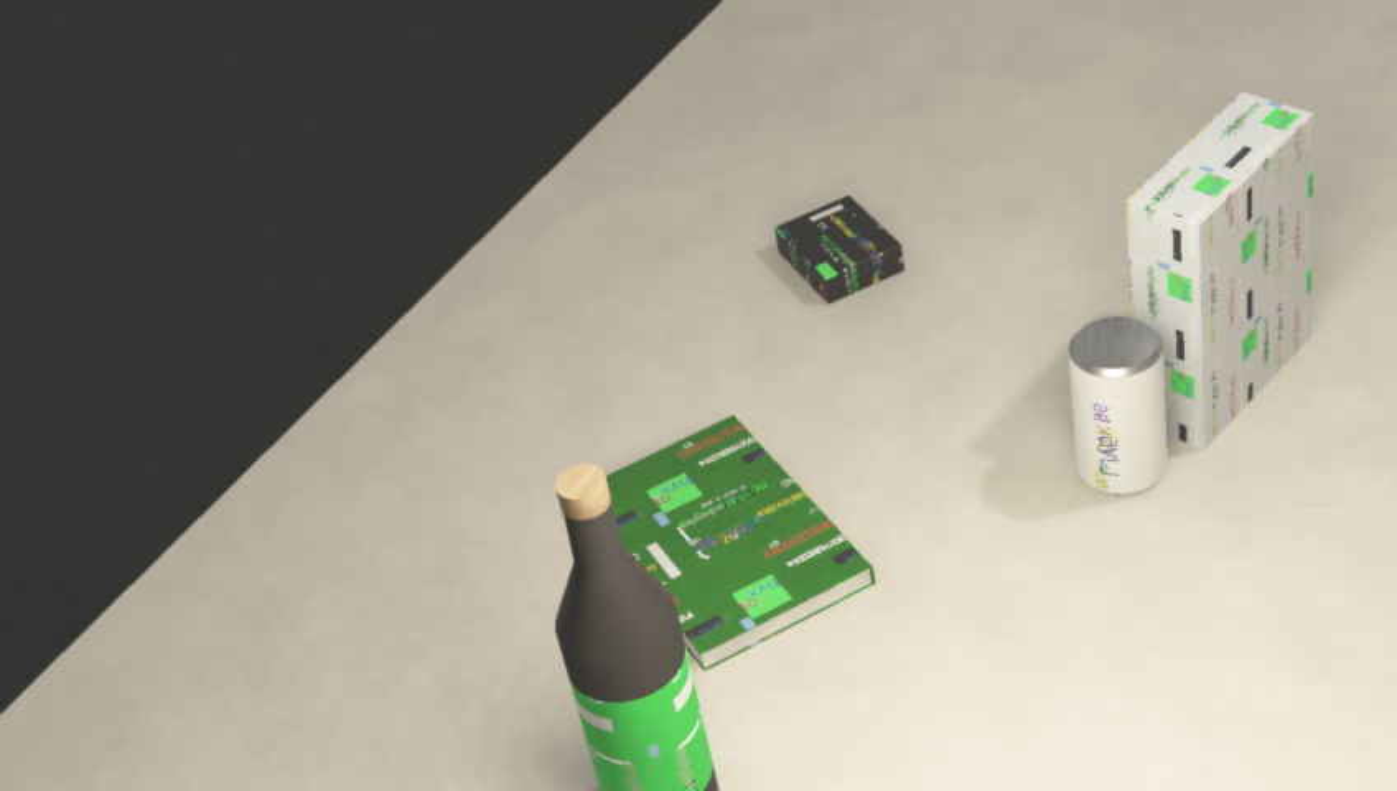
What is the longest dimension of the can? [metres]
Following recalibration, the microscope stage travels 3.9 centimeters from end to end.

0.13

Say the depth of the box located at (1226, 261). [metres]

1.65

